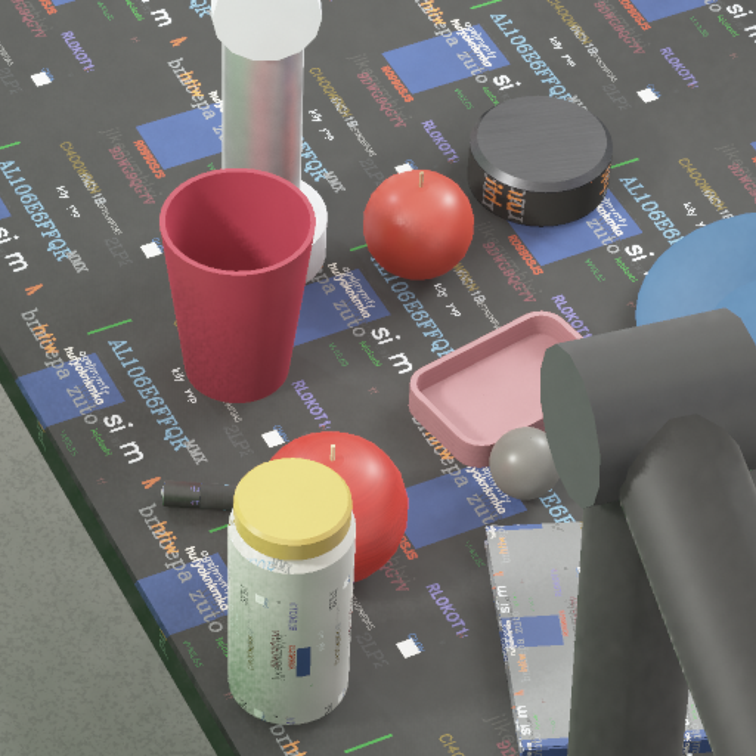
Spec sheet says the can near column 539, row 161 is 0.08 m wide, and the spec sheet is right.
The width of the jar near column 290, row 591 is 0.06 m.
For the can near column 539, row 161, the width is 0.08 m.
